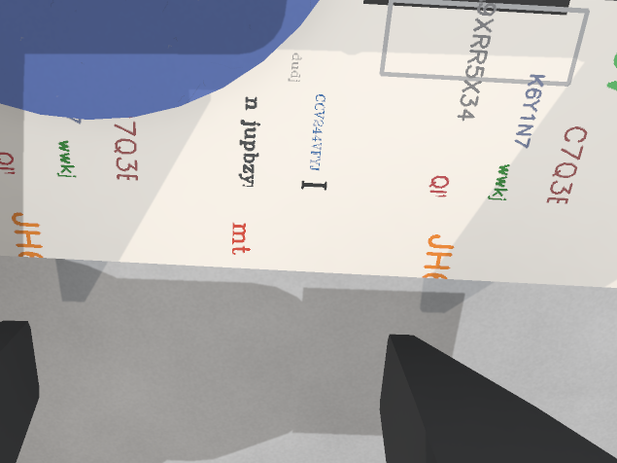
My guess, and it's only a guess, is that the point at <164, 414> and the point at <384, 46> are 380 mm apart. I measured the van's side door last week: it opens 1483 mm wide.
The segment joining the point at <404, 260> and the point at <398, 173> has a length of 17 mm.
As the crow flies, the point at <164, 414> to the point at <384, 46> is 97 mm.
